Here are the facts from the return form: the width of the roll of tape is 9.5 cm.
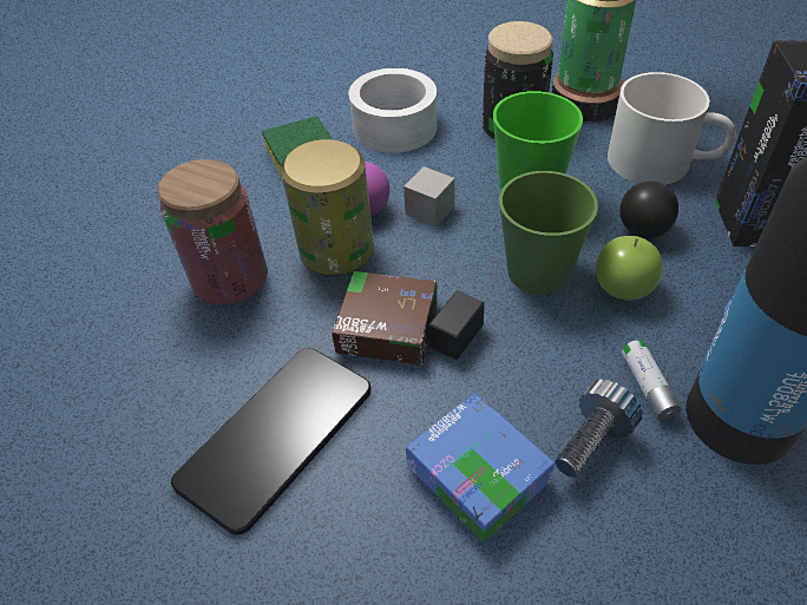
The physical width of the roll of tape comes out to 9.5 cm.
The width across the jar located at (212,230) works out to 6.8 cm.
